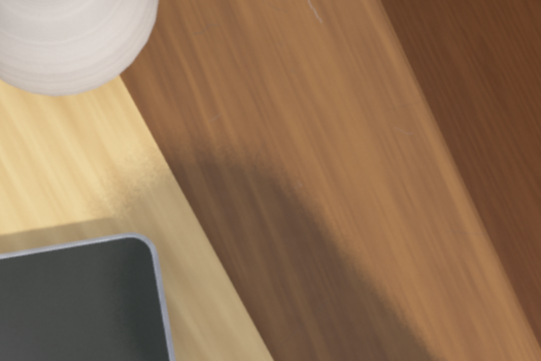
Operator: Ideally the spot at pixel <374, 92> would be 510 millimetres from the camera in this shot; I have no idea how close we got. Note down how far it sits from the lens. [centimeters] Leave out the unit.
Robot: 58.4
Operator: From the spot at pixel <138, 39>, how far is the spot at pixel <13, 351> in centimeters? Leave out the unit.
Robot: 11.8
